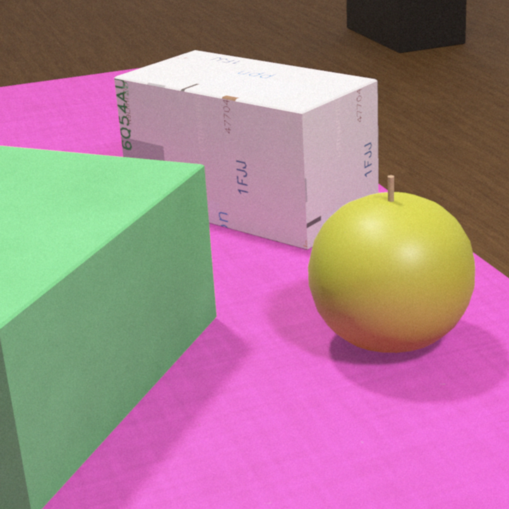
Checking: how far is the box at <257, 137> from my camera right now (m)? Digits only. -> 0.534
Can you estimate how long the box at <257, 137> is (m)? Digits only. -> 0.14
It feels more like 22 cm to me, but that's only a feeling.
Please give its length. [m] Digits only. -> 0.14
